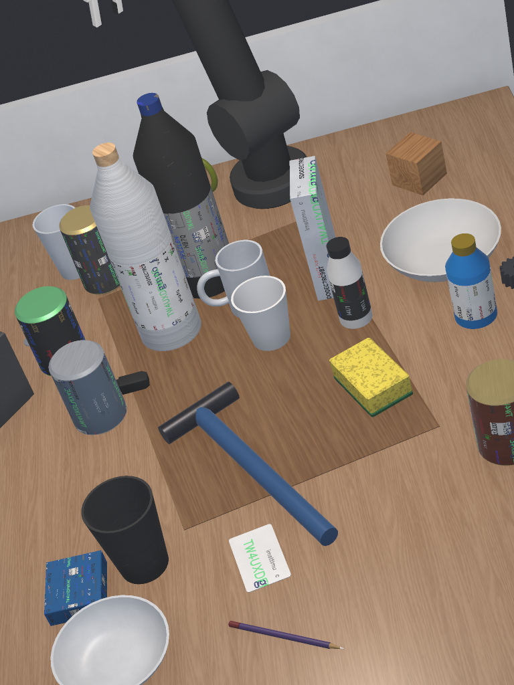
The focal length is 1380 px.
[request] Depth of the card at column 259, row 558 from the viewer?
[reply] 1.6 m.
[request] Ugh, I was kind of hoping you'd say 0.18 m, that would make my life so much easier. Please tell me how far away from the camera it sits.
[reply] 1.6 m.
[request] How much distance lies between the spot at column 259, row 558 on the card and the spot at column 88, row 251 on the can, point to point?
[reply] 0.59 m.
